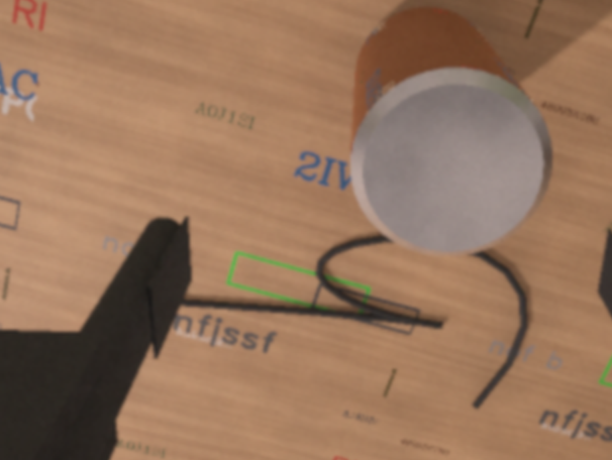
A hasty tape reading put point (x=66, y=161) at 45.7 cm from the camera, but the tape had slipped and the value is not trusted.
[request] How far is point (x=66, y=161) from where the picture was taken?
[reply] It's 37.1 cm away.
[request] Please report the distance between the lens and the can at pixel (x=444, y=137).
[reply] Around 22.3 cm.
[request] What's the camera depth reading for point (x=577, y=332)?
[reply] Maybe 39.5 cm.
